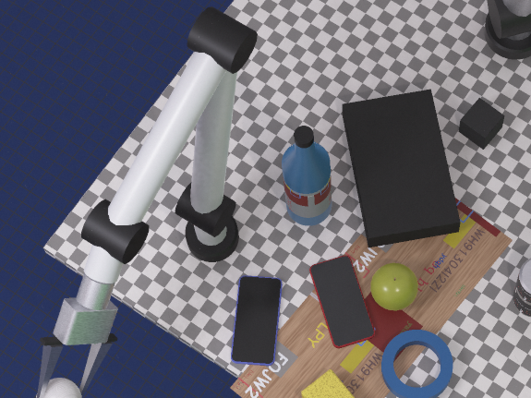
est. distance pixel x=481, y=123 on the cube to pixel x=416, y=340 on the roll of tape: 38 cm
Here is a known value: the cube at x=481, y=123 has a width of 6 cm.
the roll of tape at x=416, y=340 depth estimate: 267 cm
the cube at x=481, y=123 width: 6 cm
